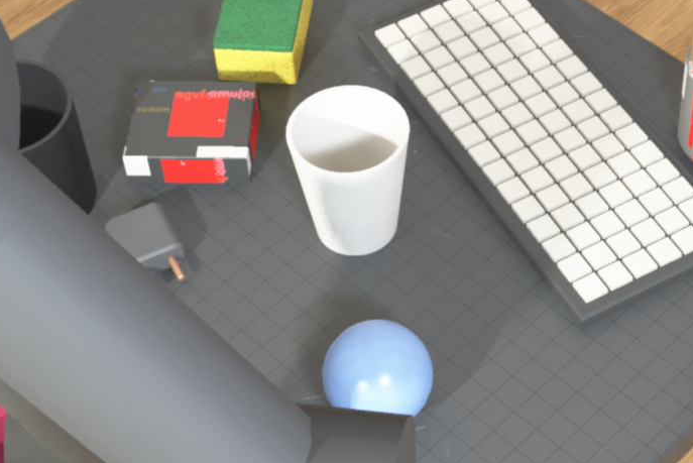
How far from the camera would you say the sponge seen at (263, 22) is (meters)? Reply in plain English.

The sponge seen at (263, 22) is at a depth of 1.259m.

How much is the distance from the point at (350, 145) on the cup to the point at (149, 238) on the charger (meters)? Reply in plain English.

In the real scene, the point at (350, 145) on the cup and the point at (149, 238) on the charger are separated by 0.145m, point to point.

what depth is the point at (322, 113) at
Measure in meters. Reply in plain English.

The point at (322, 113) has a depth from the camera of 1.145m.

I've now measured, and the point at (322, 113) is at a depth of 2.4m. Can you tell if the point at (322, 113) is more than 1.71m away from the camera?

yep

